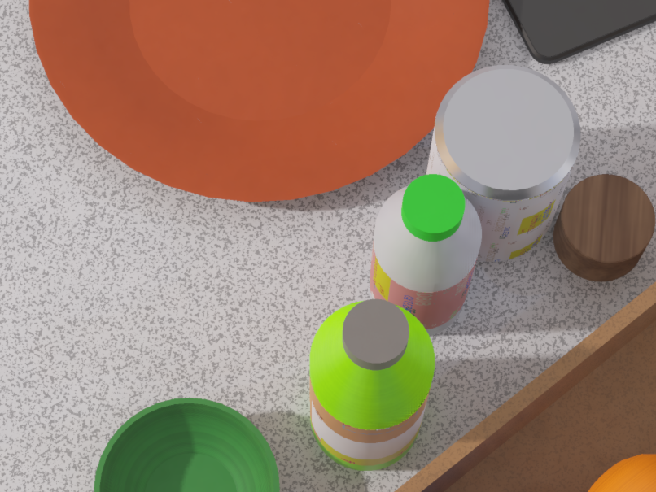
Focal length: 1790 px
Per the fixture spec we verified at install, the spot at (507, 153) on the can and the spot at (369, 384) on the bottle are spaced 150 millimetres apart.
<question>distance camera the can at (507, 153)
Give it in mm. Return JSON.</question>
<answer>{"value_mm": 897}</answer>
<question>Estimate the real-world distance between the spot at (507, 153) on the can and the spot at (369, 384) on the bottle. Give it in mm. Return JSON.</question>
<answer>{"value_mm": 150}</answer>
